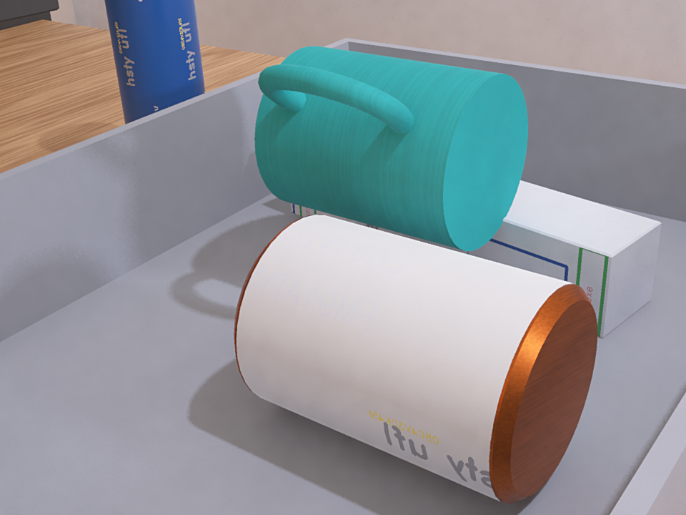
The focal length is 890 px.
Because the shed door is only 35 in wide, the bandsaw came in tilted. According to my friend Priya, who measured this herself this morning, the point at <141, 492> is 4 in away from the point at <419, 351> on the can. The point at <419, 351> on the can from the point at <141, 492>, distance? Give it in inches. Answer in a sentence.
The segment joining the point at <419, 351> on the can and the point at <141, 492> has a length of 4 in.
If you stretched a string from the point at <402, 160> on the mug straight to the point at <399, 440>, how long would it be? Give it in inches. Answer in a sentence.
The distance from the point at <402, 160> on the mug to the point at <399, 440> is 4 in.
